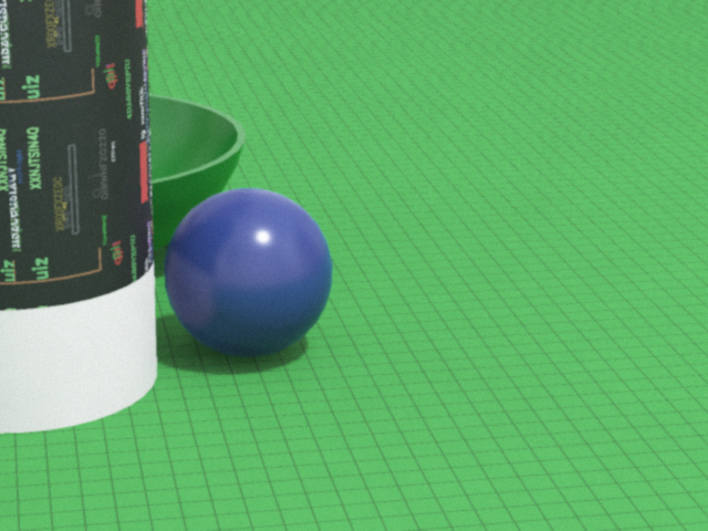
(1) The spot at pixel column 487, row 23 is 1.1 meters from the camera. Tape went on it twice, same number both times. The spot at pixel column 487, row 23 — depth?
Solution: 1.1 meters
